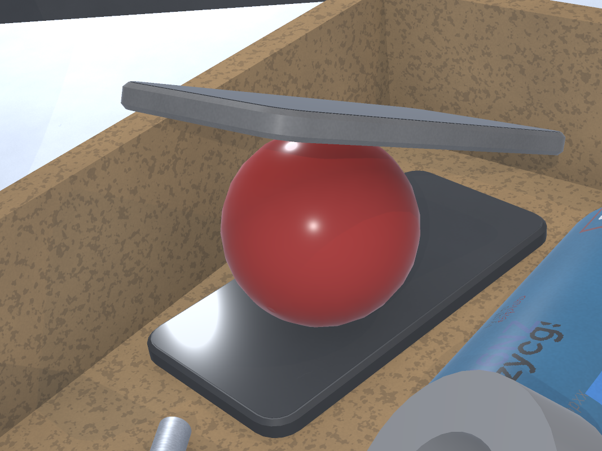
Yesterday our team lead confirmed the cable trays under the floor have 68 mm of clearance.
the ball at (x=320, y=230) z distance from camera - 320 mm
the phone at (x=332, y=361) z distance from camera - 346 mm
